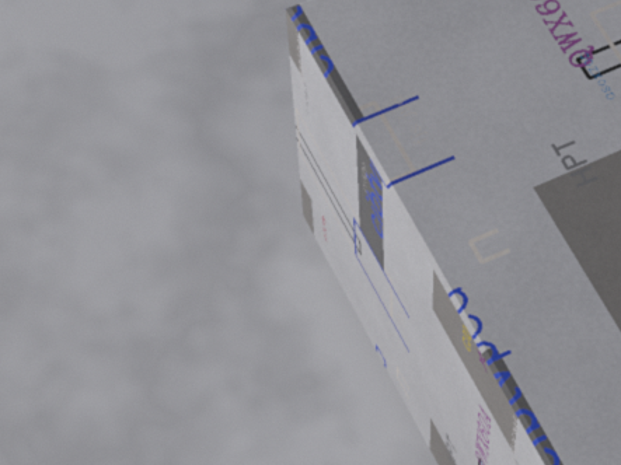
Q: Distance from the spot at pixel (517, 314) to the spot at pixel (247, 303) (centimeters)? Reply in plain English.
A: The direct distance between the spot at pixel (247, 303) and the spot at pixel (517, 314) works out to 9.9 cm.
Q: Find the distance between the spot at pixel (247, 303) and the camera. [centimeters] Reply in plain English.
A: The z-distance from the camera to the spot at pixel (247, 303) is 43.6 cm.
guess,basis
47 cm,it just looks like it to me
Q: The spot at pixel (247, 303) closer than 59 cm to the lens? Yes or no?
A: yes
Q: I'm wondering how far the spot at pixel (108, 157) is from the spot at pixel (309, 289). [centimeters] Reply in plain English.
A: Going straight from the spot at pixel (309, 289) to the spot at pixel (108, 157) covers 5.3 cm.
